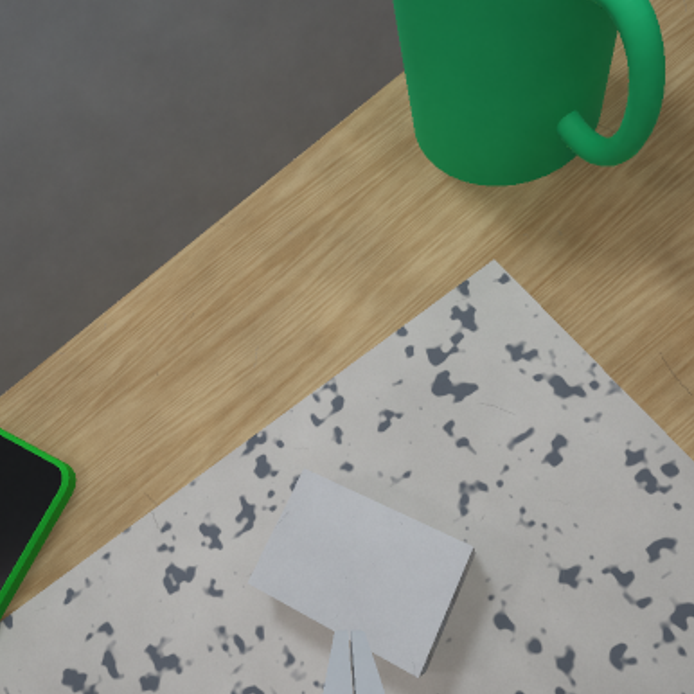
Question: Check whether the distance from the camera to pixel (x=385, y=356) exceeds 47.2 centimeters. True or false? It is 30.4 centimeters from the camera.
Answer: false

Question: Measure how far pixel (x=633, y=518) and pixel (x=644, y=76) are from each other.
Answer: ~16.3 centimeters

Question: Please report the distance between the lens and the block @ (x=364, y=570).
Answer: ~24.2 centimeters

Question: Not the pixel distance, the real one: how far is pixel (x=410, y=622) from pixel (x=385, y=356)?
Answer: ~12 centimeters

